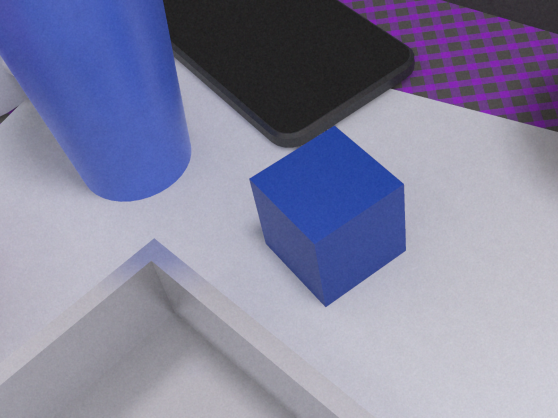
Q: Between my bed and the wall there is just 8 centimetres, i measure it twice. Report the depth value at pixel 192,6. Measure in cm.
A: 38 centimetres
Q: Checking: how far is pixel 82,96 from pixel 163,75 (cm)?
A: 3 centimetres
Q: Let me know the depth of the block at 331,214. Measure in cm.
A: 25 centimetres
